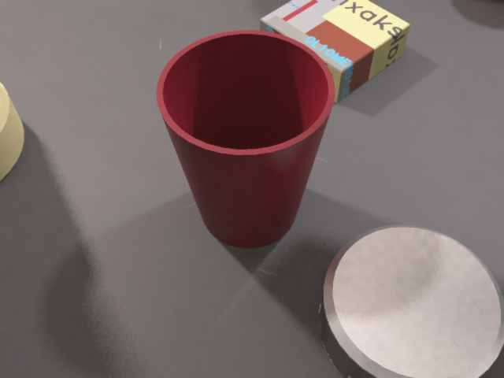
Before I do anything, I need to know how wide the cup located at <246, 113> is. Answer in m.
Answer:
about 0.076m
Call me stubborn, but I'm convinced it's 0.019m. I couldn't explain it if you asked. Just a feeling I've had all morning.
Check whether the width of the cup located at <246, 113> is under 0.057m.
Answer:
nope
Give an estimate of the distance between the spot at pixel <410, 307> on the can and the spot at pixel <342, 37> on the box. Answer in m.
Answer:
about 0.202m
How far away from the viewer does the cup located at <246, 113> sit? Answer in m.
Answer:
about 0.318m
